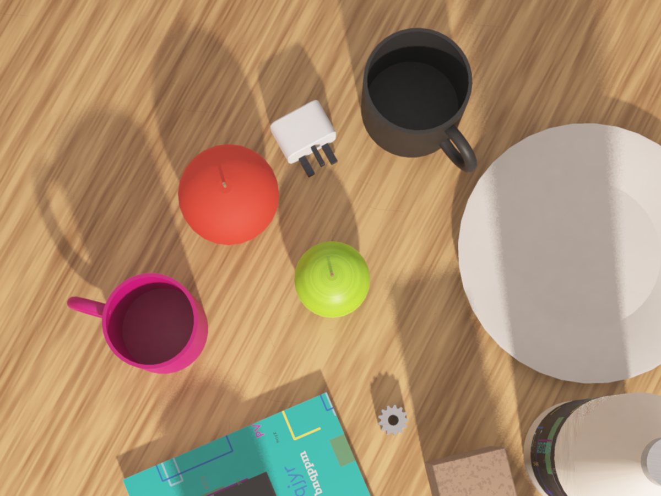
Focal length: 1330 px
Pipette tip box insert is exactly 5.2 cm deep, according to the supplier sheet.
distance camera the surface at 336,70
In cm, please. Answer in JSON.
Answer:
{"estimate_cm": 114.1}
